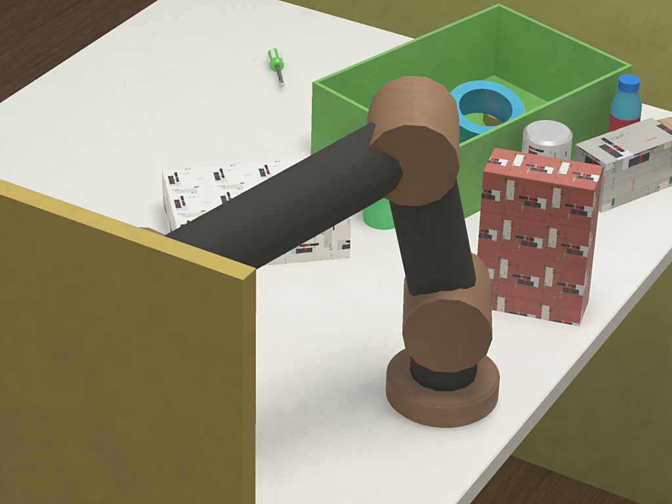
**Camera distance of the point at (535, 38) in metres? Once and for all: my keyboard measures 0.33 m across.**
Roughly 3.04 m from the viewpoint.

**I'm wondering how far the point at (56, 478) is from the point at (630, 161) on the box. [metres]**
It comes to 1.17 m.

